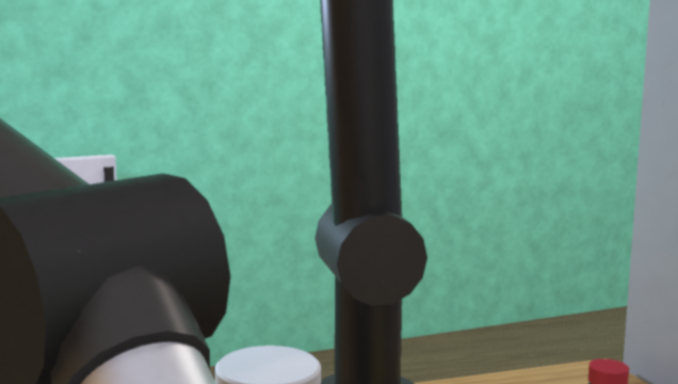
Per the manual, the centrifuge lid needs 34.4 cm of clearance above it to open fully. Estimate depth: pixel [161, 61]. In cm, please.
287.4 cm.
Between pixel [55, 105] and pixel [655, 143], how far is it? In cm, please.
217.9 cm.
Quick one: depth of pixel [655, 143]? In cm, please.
98.4 cm.
